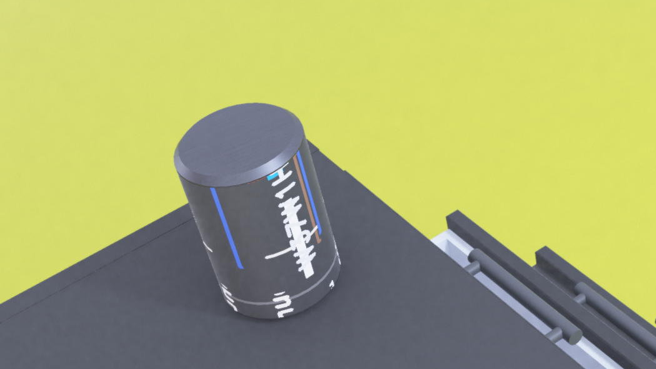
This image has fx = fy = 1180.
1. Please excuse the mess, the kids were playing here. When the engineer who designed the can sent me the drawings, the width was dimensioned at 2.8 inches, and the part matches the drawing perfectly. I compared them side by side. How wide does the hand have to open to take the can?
I'll go with the given 2.8 inches.
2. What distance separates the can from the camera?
24.9 inches from the camera.
